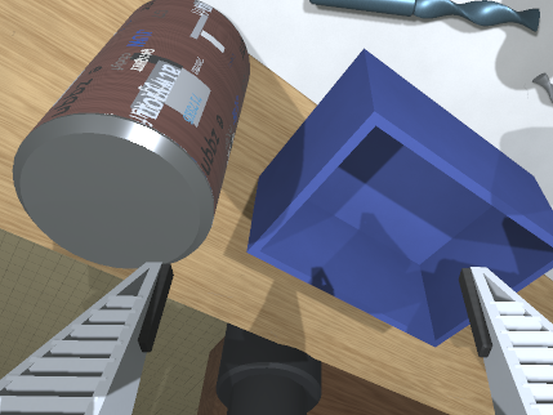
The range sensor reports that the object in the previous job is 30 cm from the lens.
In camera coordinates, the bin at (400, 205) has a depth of 31.5 cm.
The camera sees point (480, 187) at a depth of 22.5 cm.
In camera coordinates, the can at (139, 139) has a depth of 15.7 cm.
